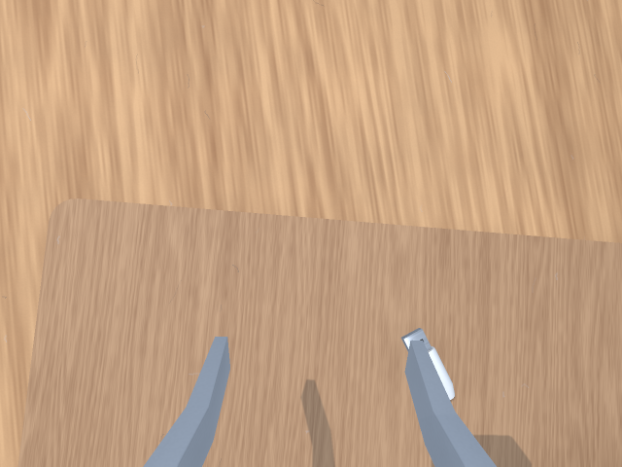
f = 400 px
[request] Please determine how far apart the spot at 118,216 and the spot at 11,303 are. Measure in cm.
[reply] approx 6.9 centimetres
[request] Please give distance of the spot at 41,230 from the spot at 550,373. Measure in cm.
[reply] Around 29.2 centimetres.
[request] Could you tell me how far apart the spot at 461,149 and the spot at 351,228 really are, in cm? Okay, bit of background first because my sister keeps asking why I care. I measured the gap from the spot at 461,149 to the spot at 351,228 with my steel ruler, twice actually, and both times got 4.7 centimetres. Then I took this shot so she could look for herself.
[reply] 4.7 centimetres, as you mentioned.
